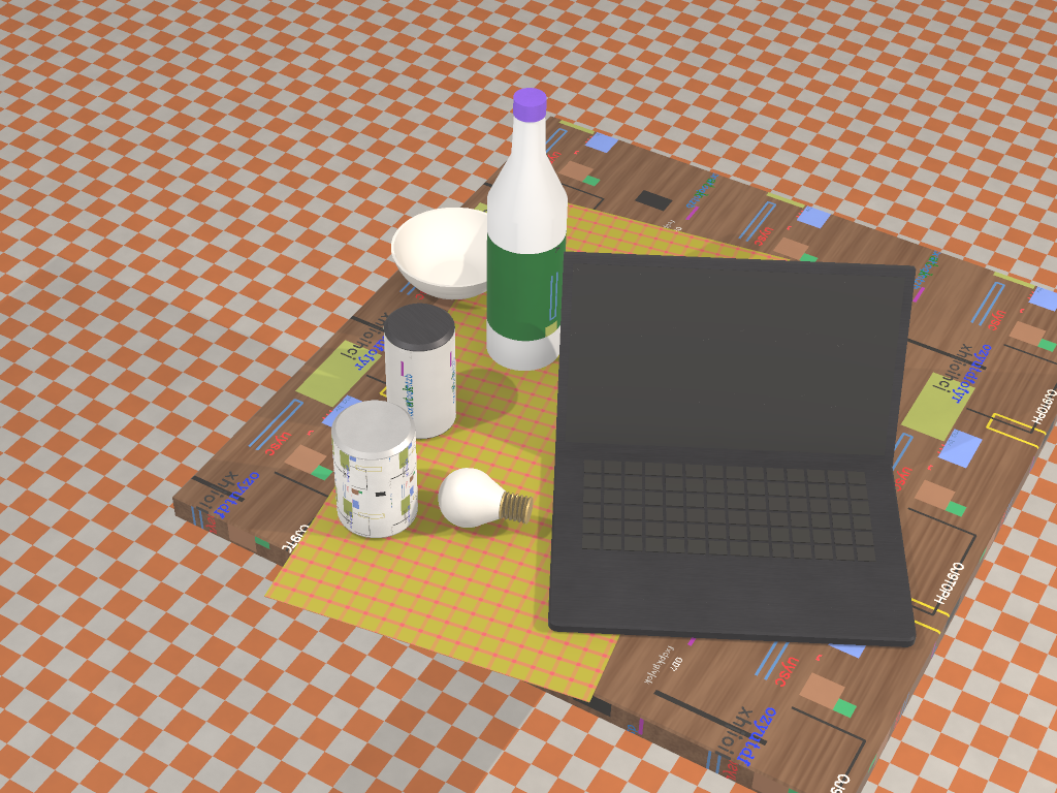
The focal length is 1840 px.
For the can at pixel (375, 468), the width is 7cm.
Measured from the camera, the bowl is 196cm away.
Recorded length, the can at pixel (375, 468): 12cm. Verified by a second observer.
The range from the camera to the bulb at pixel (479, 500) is 158cm.
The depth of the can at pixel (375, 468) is 154cm.
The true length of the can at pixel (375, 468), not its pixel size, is 12cm.
